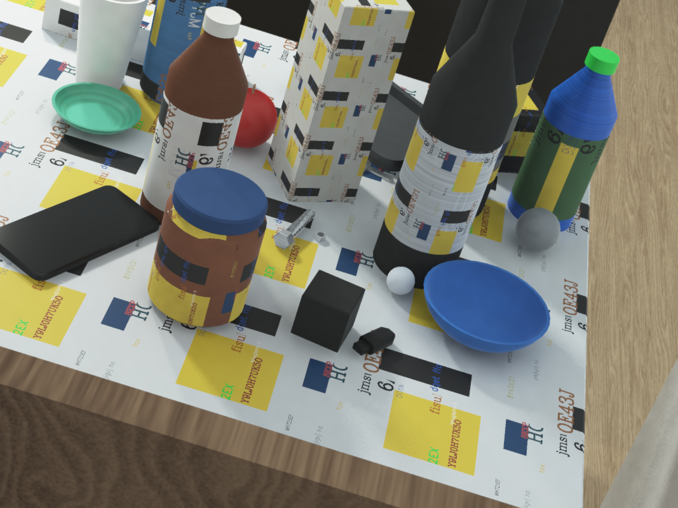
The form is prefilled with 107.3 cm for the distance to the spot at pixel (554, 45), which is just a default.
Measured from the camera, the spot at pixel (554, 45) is 182.5 cm away.
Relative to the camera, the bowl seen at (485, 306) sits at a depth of 128.5 cm.
